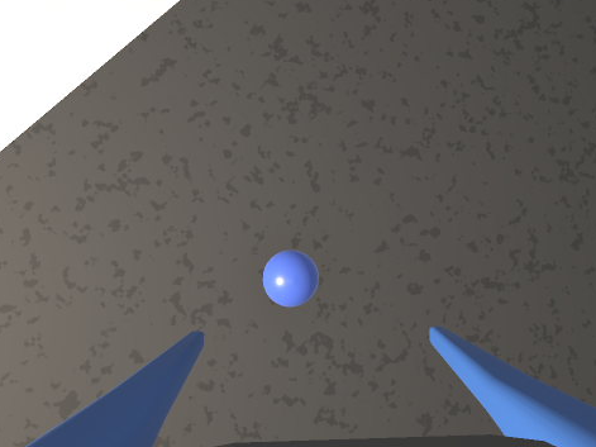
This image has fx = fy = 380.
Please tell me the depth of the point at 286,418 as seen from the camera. 31.2 cm
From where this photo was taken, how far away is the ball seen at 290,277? 27.2 cm
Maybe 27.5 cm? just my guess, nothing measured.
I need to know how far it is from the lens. 27.2 cm
